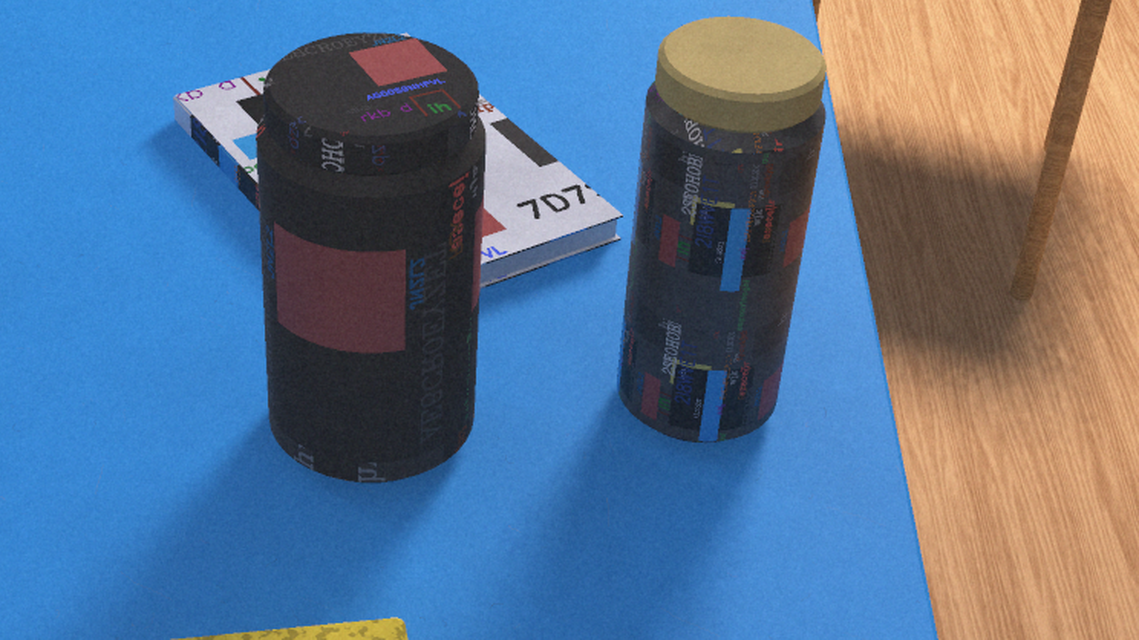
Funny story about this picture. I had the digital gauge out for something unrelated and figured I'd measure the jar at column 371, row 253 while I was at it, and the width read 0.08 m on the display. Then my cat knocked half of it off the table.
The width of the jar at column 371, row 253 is 0.08 m.
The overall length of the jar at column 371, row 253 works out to 0.17 m.
